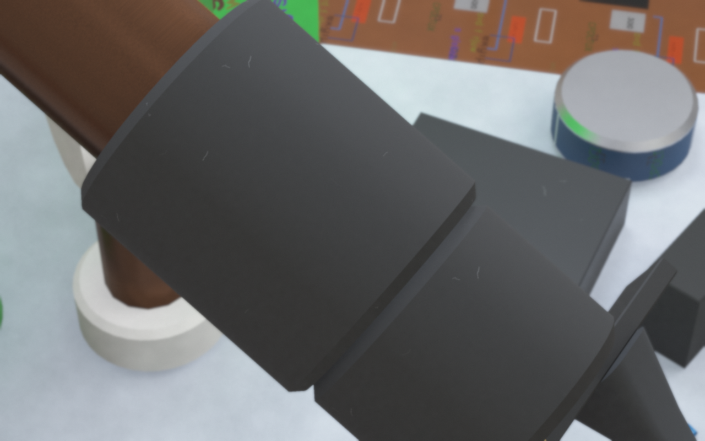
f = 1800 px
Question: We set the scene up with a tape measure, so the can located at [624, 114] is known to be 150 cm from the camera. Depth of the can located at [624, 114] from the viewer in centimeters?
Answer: 150

